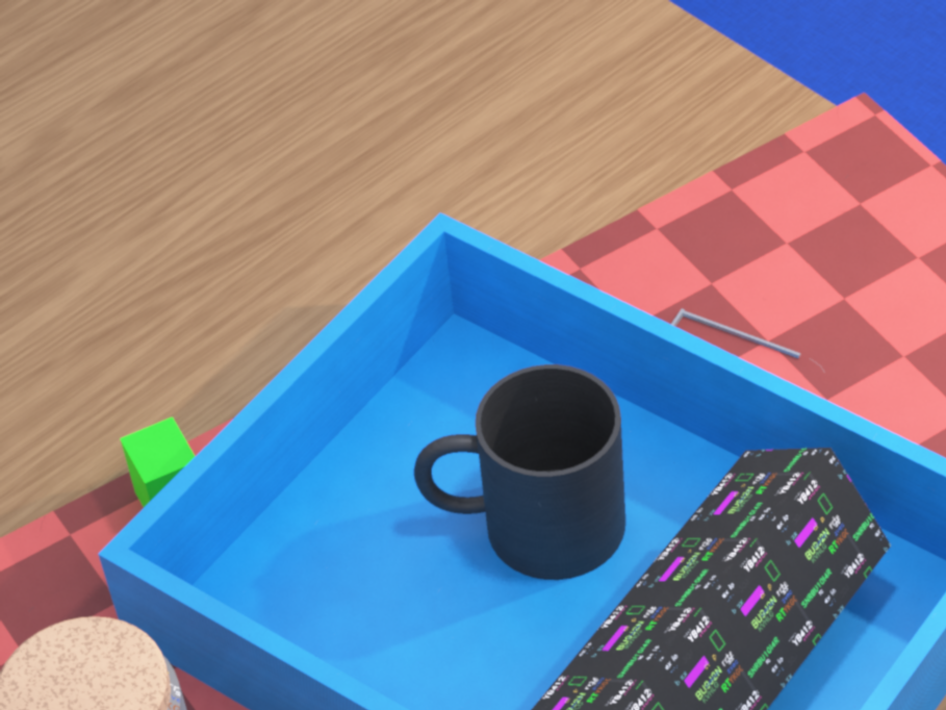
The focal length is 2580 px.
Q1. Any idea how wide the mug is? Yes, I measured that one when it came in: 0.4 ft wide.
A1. 0.4 ft wide.

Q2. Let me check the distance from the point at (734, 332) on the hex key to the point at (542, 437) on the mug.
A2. It comes to 0.6 ft.

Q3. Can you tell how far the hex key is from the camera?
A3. The depth is 5.5 ft.

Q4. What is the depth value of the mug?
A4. 5.1 ft from the camera.

